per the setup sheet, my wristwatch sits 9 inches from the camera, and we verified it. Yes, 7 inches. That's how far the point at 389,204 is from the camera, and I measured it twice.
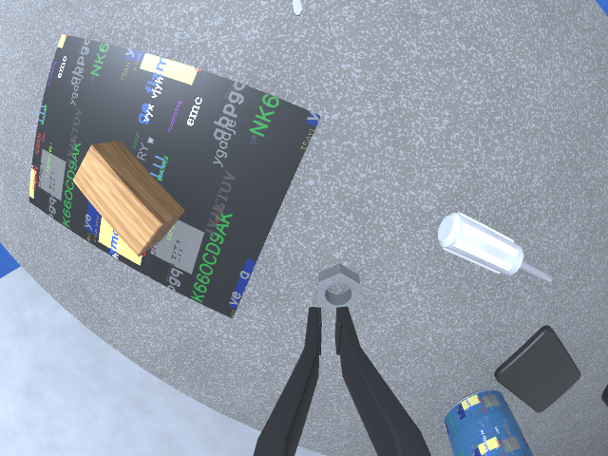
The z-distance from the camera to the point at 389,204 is 7 inches.
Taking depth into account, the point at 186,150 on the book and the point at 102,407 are 21 inches apart.
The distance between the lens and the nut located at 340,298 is 8 inches.
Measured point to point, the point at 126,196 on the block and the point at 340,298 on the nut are 6 inches apart.
